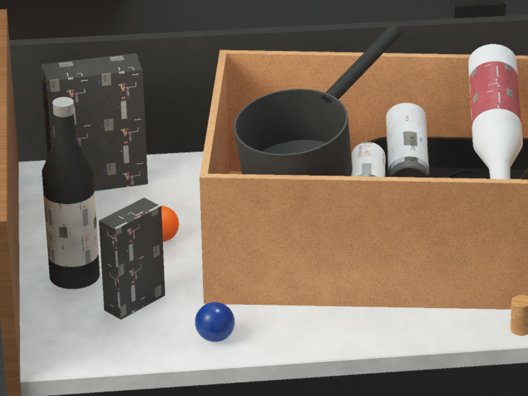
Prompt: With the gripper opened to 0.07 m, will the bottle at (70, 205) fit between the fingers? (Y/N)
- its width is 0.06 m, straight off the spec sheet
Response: Y

